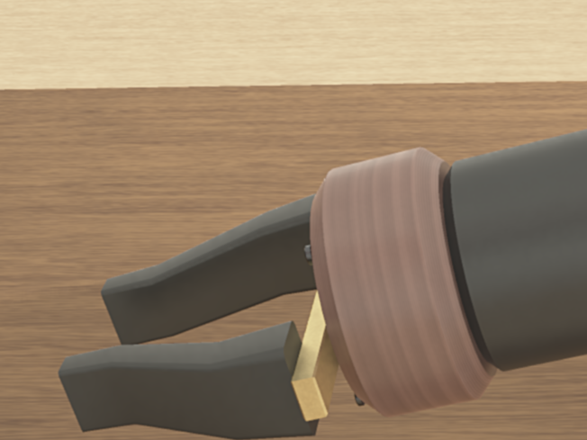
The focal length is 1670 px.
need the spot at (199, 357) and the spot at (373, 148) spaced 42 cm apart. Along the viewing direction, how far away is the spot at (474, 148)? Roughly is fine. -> approximately 116 cm
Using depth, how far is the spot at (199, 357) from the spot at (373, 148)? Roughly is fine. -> approximately 76 cm
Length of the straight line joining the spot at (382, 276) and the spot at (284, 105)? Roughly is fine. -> approximately 86 cm
